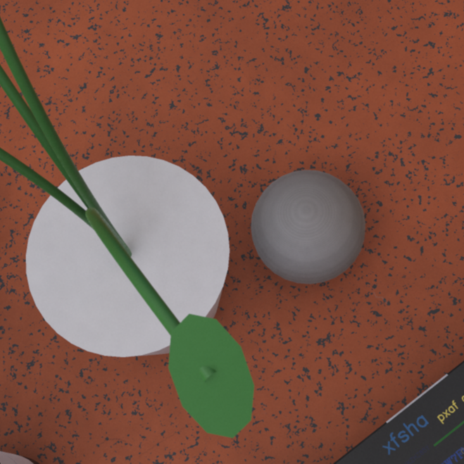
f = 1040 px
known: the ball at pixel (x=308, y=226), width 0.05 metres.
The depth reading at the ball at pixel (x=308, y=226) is 0.44 metres.
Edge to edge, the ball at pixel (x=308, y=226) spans 0.05 metres.
